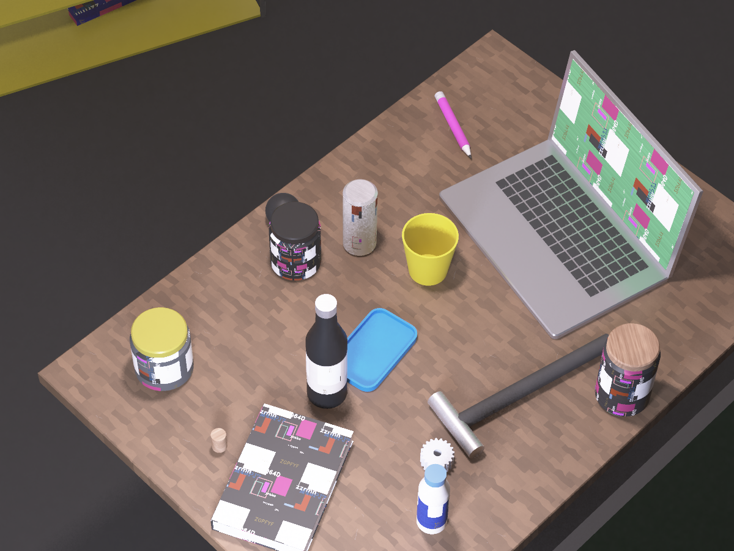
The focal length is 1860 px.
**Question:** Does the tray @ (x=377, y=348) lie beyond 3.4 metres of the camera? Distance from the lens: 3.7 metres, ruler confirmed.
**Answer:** Yep

